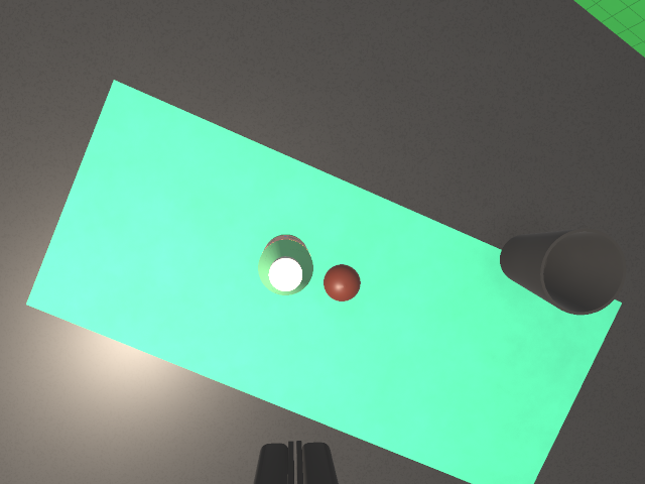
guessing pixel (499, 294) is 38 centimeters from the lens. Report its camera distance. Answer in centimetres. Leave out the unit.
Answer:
54.7
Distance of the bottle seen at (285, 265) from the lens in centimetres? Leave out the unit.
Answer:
38.7
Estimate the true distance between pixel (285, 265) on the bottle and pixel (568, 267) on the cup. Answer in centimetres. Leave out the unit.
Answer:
33.4
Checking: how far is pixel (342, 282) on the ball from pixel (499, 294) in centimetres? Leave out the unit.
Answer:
20.4
